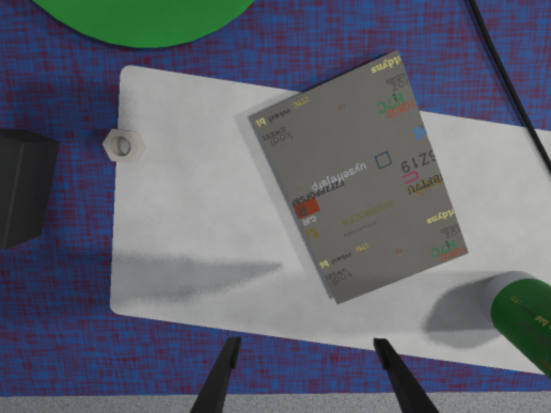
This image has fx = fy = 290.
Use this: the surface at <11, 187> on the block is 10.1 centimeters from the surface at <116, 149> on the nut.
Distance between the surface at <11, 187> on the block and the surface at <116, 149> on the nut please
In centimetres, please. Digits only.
10.1
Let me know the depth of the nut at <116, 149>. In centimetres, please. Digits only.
32.5
